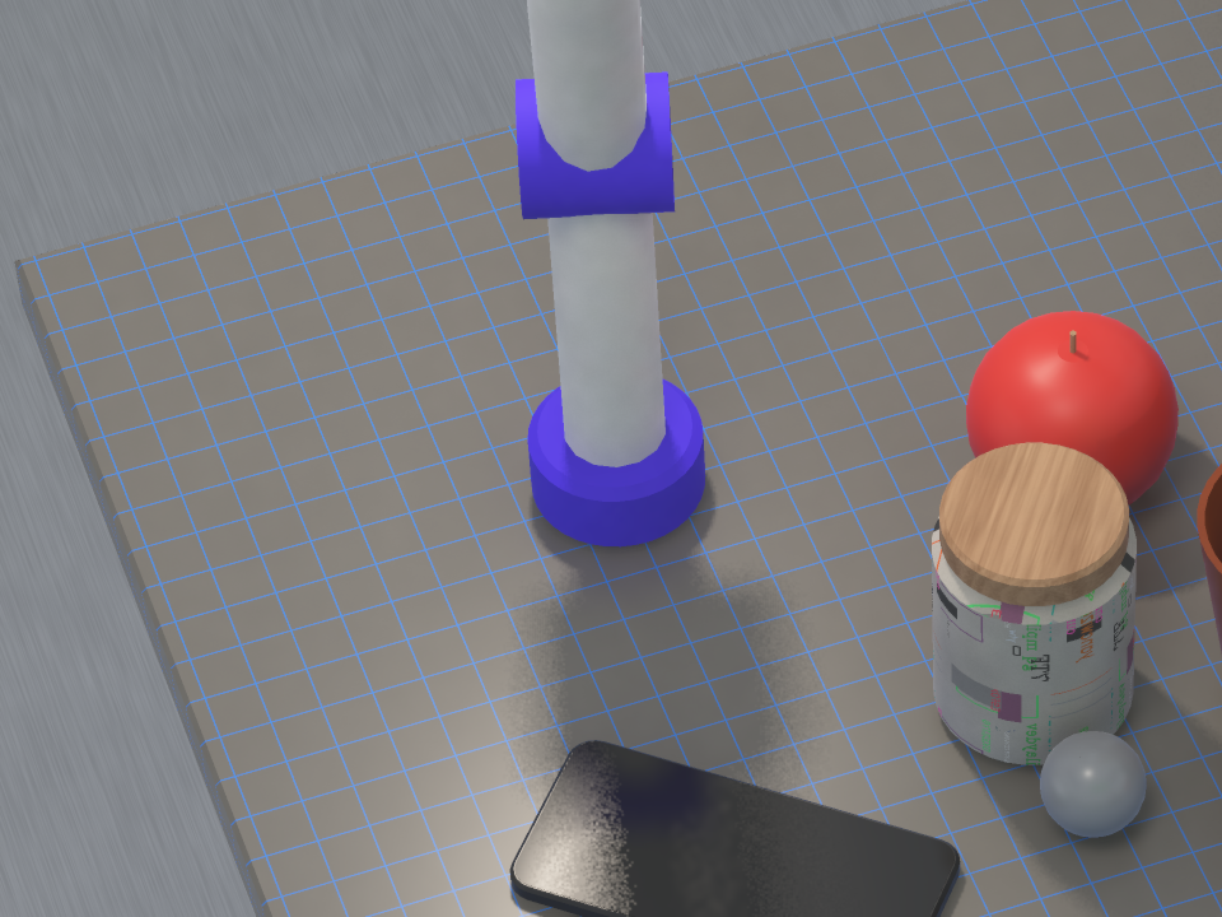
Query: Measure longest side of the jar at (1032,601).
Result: 0.12 metres.
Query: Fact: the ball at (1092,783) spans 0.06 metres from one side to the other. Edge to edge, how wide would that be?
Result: It's 0.06 metres.
